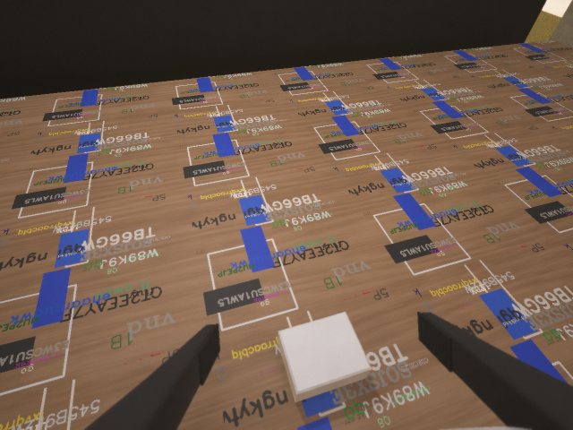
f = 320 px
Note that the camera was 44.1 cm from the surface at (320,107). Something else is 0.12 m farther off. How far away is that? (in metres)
0.561 m

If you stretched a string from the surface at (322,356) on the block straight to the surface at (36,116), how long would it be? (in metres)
About 0.45 m

